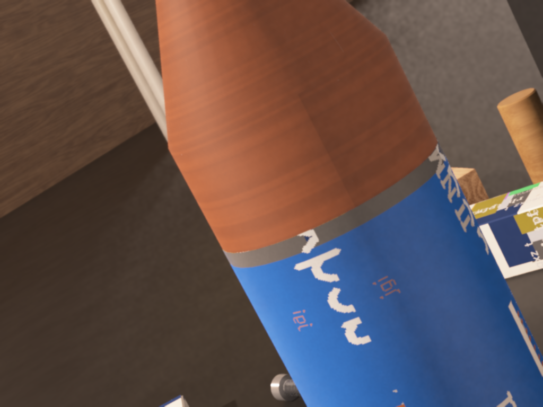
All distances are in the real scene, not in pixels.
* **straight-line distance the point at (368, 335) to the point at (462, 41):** 144.2cm
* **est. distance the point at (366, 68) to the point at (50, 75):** 307.3cm
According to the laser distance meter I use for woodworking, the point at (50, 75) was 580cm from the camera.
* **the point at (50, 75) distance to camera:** 580cm
